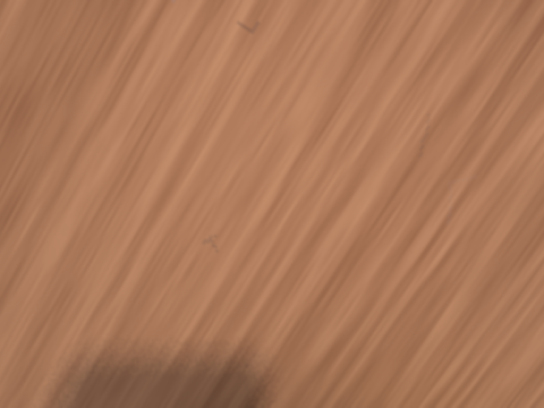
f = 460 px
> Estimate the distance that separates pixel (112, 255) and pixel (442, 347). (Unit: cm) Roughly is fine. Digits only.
9
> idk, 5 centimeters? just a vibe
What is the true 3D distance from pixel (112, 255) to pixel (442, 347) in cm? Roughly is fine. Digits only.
9
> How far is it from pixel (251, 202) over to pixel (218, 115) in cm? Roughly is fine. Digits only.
2
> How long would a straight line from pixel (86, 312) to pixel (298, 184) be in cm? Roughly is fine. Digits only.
6
